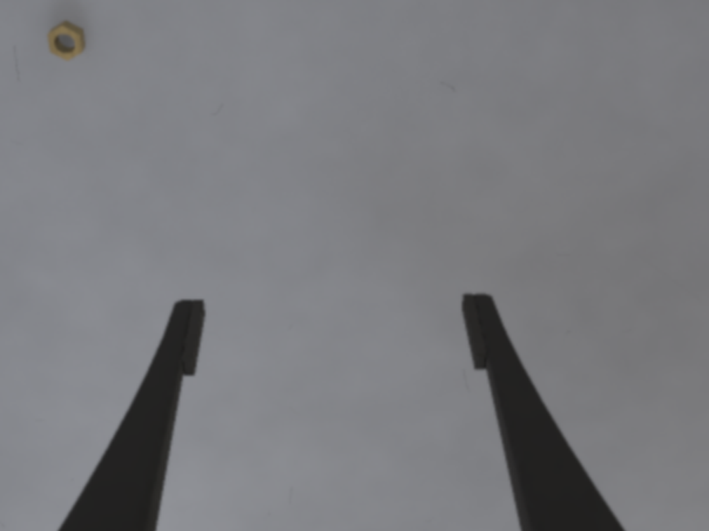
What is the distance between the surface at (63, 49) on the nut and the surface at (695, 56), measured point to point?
About 192 mm.
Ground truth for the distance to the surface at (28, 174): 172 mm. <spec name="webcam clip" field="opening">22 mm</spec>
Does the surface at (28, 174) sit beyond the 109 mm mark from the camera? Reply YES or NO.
YES.
